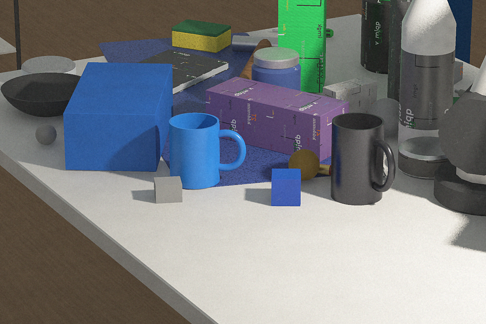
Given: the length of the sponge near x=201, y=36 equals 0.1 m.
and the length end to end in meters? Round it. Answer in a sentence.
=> The answer is 0.1 m.
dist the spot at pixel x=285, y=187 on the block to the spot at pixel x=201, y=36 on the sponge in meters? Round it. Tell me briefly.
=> 0.7 m
